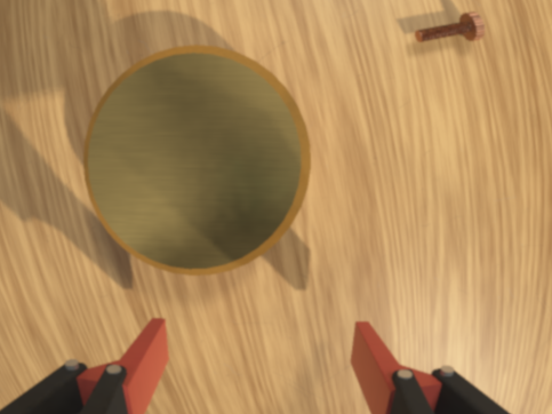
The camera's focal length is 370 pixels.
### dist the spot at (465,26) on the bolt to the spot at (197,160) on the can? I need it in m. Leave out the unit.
0.138

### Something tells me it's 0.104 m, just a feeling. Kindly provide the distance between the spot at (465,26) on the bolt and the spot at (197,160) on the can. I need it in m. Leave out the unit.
0.138

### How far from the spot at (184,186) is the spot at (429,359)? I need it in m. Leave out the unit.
0.161

